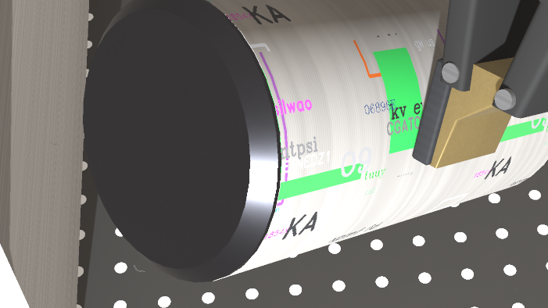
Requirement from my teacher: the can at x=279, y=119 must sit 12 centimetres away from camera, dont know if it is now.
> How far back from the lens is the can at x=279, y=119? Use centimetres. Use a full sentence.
The depth of the can at x=279, y=119 is 23.6 centimetres.
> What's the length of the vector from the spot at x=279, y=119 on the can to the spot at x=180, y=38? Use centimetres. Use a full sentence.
Taking depth into account, the spot at x=279, y=119 on the can and the spot at x=180, y=38 are 2.9 centimetres apart.
